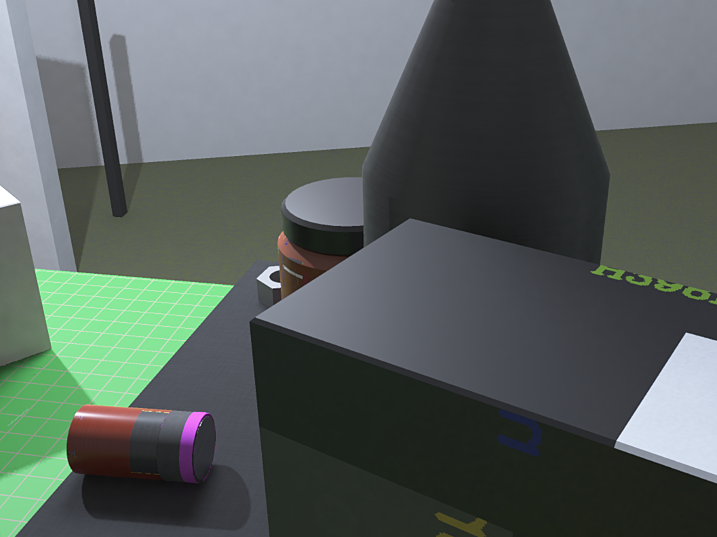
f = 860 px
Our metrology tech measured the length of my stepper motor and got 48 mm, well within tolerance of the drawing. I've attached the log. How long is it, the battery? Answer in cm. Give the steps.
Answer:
Depth ≈ 40.9 cm
Opposite edges: (67, 437), (214, 448)
Span in the image = sqrt((214 - 67)^2 + (448 - 437)^2) = 147 px
Physical span = depth * span in the image / focal length = 40.9 * 147 / 860 = 7.0 cm
